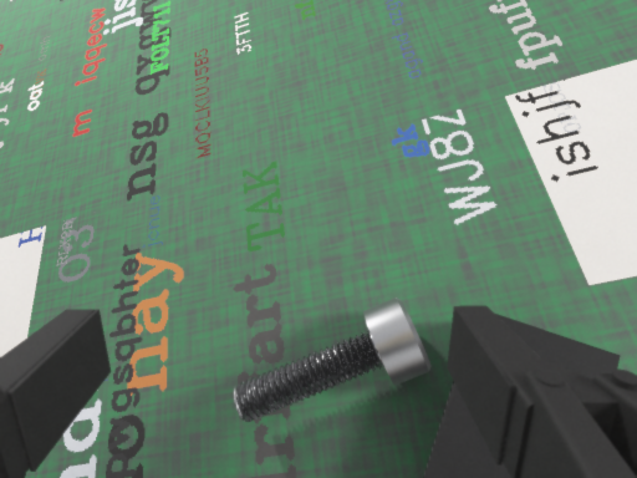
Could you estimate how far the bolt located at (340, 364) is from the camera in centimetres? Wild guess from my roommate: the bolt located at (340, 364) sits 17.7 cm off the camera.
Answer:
15.6 cm
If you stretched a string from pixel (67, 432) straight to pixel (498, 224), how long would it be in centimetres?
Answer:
22.6 cm
